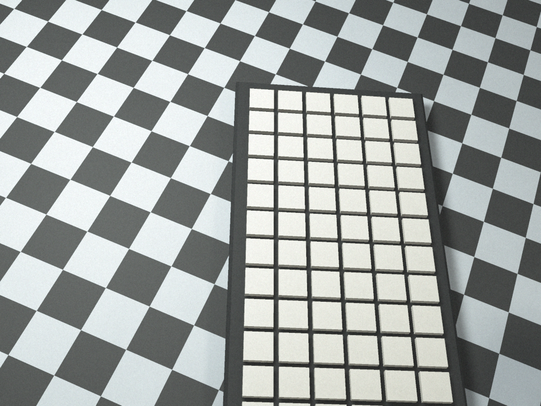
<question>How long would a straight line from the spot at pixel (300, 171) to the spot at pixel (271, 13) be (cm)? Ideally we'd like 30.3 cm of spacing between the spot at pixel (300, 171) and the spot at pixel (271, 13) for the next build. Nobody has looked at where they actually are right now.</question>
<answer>About 15.7 cm.</answer>
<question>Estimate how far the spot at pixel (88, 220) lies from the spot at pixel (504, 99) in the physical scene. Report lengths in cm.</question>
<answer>I get 30.5 cm.</answer>
